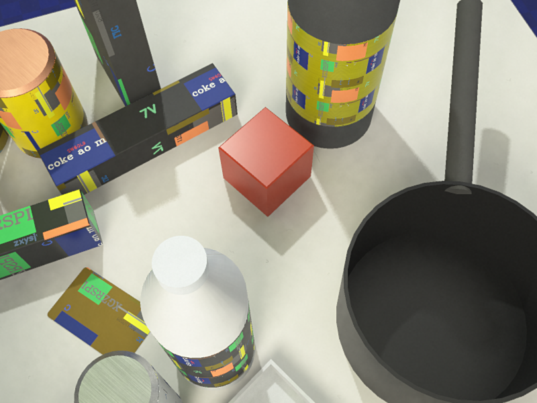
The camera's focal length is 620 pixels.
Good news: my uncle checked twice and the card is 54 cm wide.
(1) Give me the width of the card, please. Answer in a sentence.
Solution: It looks closer to 54 millimeters, so I'd double-check that 54 cm.
